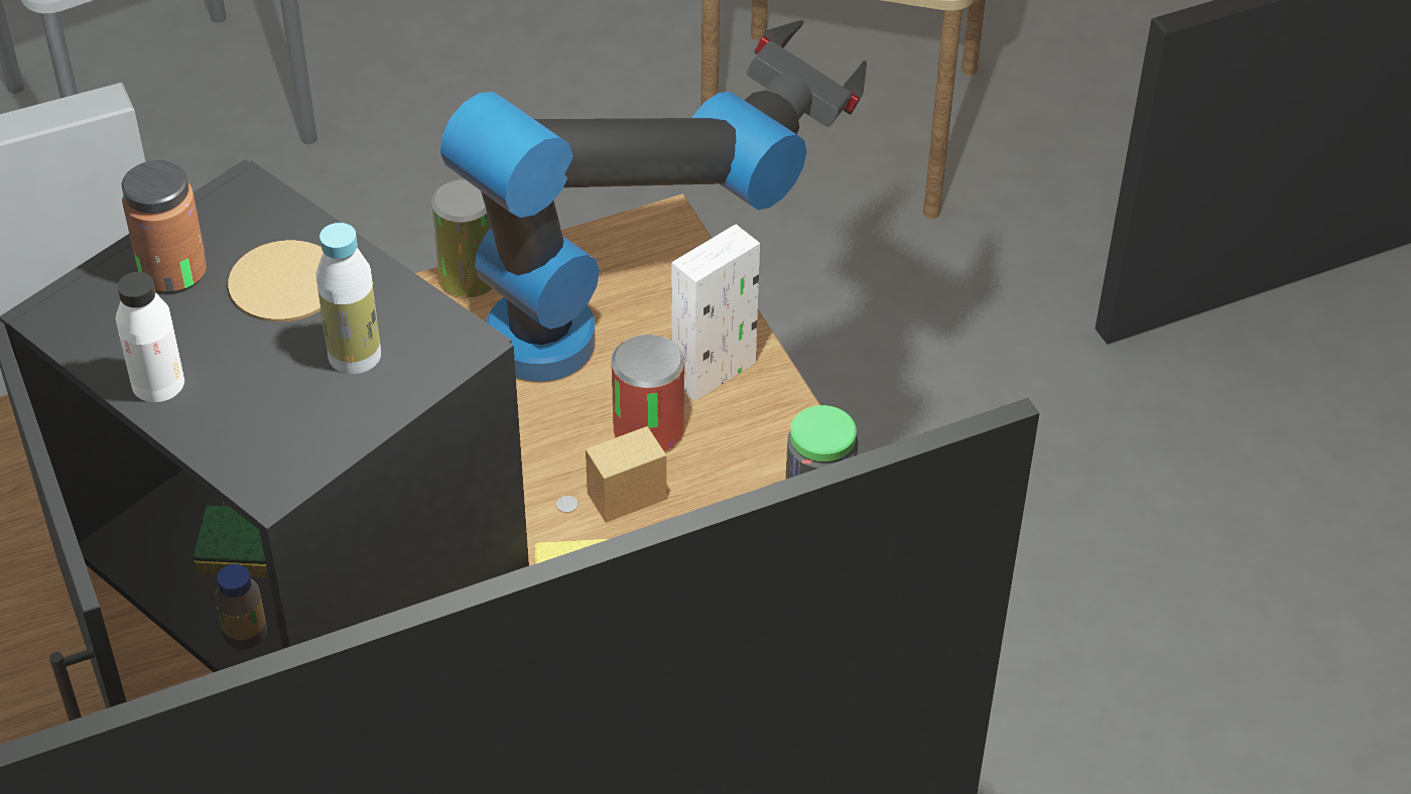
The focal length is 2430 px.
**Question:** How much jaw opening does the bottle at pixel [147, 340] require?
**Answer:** 0.04 m.

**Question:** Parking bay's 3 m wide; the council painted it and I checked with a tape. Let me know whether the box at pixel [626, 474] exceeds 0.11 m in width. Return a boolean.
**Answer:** False

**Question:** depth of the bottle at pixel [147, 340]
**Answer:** 2.05 m.

